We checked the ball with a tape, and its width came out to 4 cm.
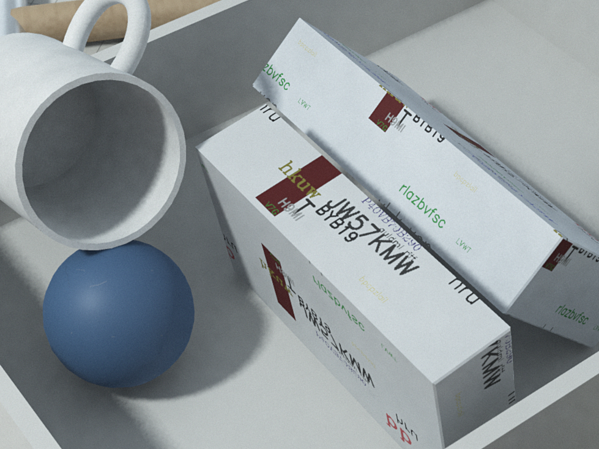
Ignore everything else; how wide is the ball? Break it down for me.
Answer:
Physical span = 4.0 cm, as given
There's nothing to calculate: the width is 4.0 cm.
